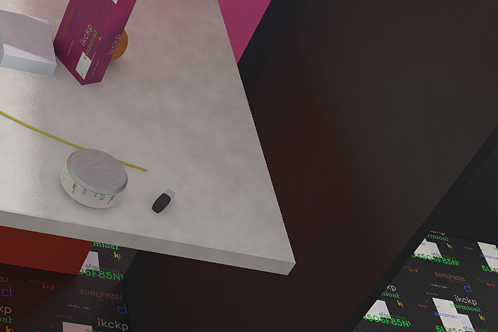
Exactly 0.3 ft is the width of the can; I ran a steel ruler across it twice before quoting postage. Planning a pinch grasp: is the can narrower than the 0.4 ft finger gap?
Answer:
yes
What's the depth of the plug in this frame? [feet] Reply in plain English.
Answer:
4.9 ft.
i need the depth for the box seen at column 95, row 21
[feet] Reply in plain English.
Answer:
5.2 ft.
